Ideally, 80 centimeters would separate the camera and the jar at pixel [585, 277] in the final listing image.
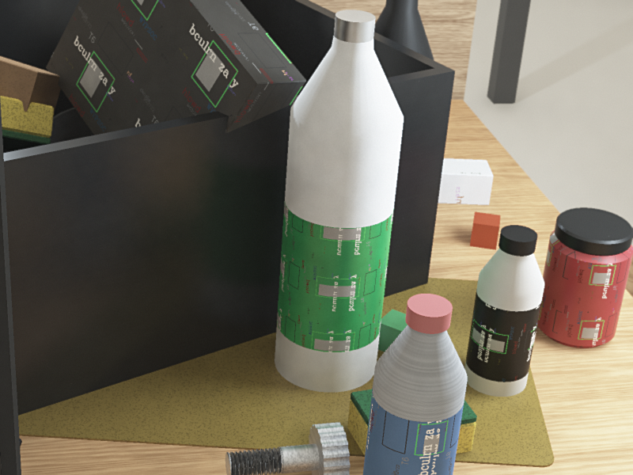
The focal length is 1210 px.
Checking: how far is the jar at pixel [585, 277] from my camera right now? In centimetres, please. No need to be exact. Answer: 106
